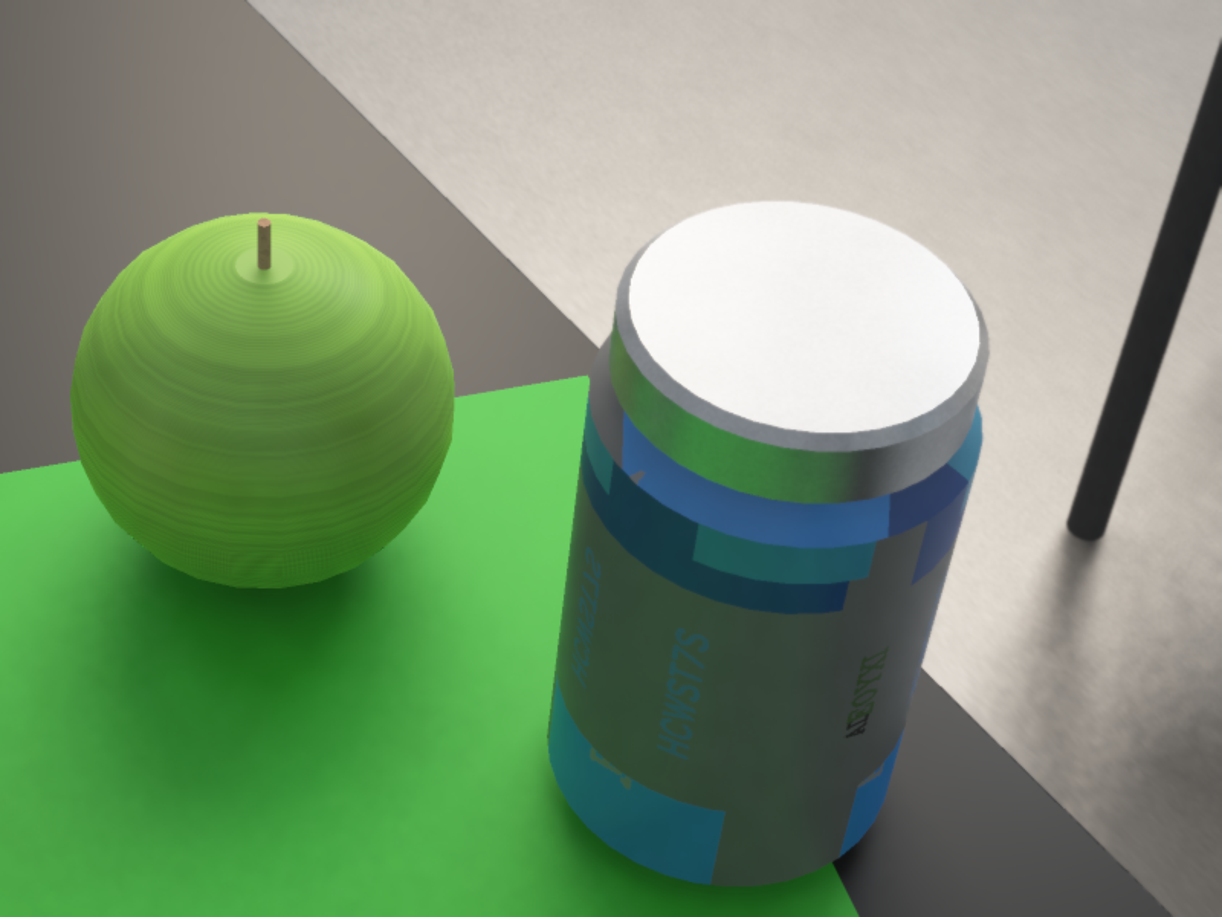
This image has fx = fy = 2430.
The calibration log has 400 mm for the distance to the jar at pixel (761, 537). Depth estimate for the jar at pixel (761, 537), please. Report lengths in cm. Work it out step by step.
Depth = 40.0 cm (as stated)
No estimate is needed, so the answer is 40.0 cm.
